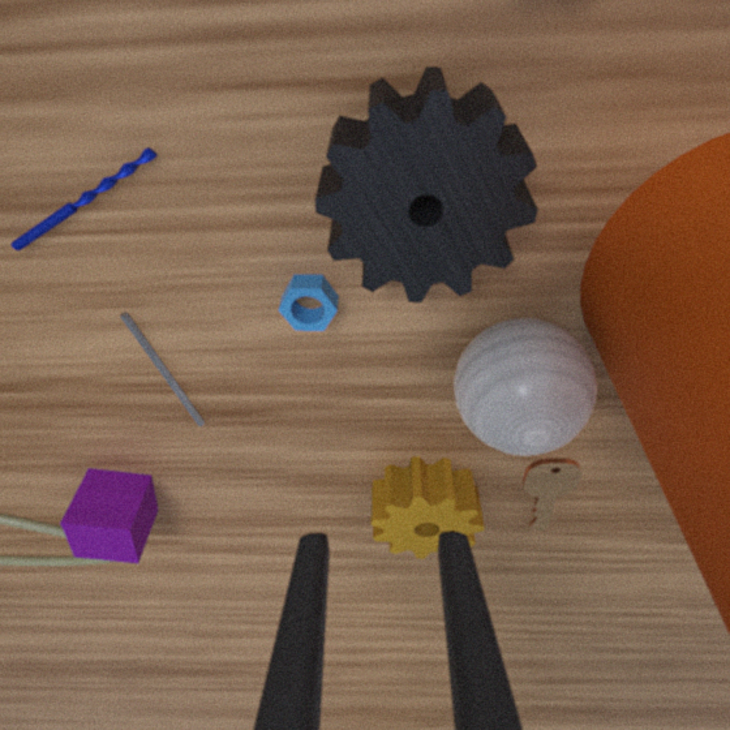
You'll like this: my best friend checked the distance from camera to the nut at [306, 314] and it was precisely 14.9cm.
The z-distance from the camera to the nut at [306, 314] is 14.9cm.
